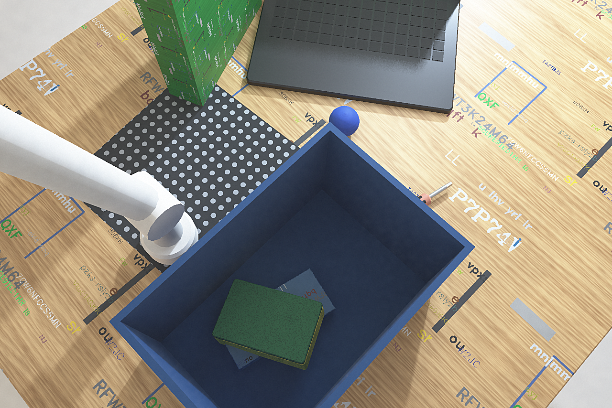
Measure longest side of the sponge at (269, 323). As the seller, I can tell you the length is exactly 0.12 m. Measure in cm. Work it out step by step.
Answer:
Physical size ~ 12.0 cm (your figure)
So the length is 12.0 cm.
